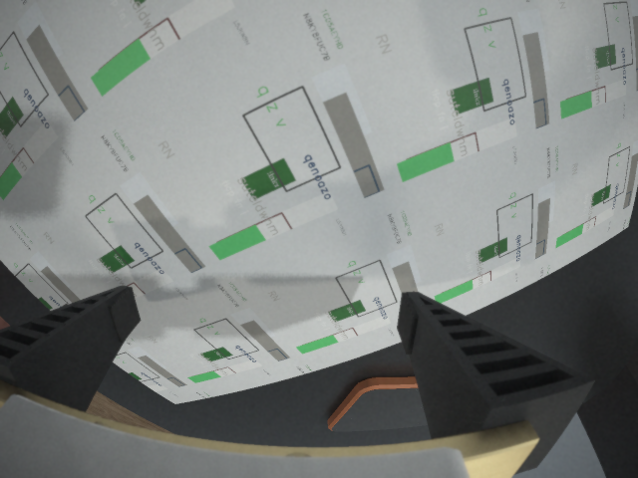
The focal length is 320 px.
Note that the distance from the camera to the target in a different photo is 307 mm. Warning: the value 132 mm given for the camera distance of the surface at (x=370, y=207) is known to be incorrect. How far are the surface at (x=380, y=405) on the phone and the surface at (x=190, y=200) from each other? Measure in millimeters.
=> Around 162 mm
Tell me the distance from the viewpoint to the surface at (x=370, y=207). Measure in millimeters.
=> Around 101 mm
